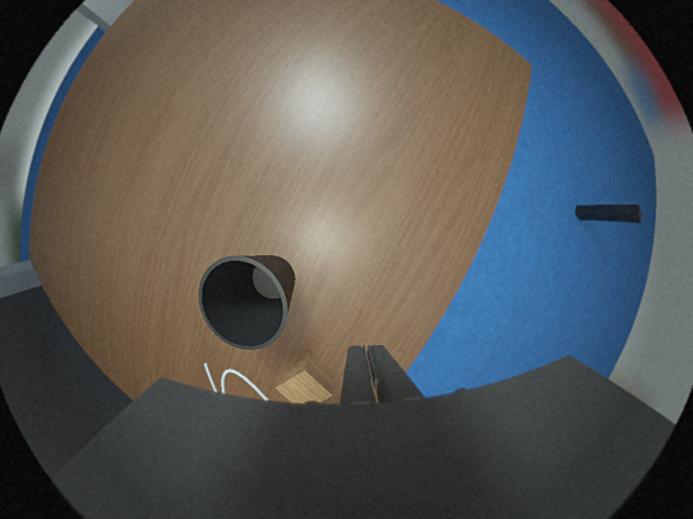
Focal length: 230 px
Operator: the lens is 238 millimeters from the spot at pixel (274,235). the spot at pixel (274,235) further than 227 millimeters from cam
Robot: yes
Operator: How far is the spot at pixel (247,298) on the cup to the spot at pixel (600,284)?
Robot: 2745 millimeters
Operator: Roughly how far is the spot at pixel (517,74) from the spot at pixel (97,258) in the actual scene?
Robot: 777 millimeters
